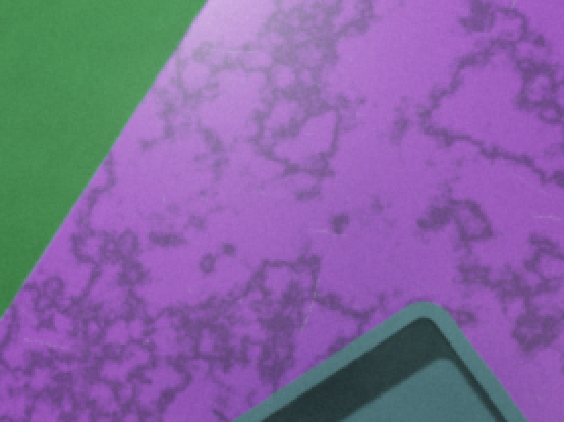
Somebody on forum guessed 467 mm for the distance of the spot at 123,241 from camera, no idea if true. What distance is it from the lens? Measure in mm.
364 mm
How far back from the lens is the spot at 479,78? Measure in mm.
358 mm
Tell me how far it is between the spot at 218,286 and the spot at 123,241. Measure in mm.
60 mm
